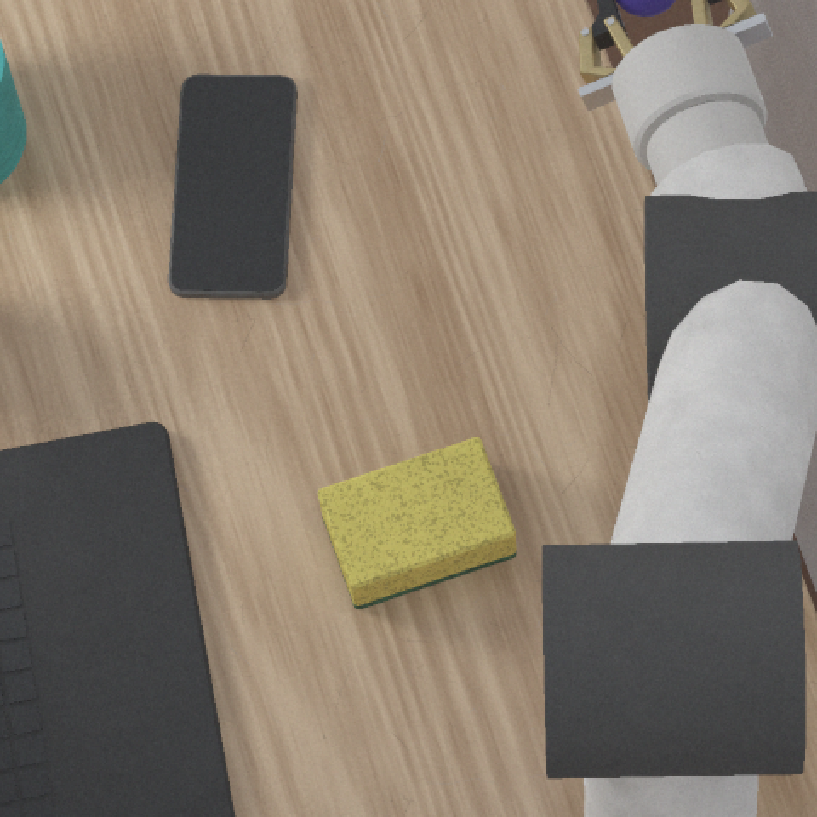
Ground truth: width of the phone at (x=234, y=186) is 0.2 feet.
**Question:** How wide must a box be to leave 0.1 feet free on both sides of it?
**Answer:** 0.4 feet

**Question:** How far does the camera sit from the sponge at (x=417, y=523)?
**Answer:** 6.3 feet

